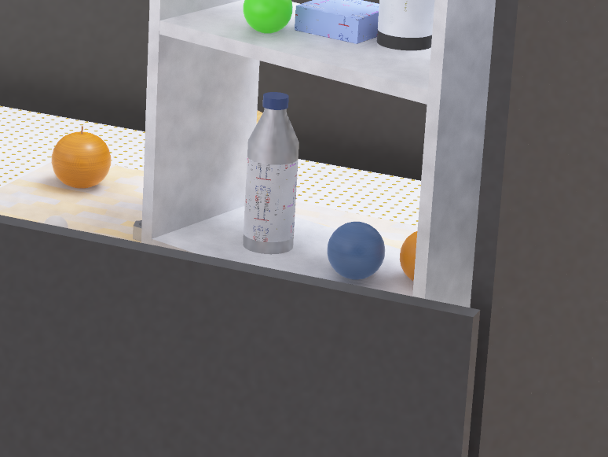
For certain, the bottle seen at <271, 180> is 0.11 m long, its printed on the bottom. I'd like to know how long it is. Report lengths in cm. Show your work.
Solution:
True size = 11.0 cm (as stated)
No estimate is needed, so the answer is 11.0 cm.
